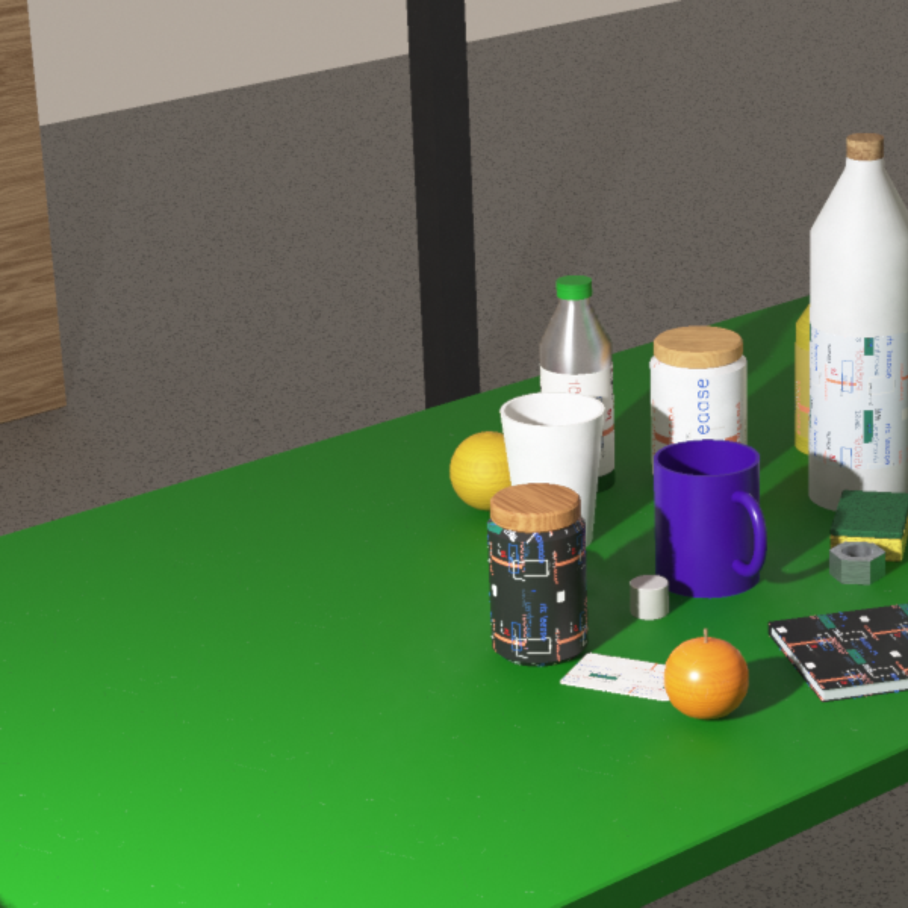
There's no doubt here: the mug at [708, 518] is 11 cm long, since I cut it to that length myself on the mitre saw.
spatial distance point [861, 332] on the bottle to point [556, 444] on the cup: 23 cm.
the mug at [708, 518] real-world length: 11 cm.
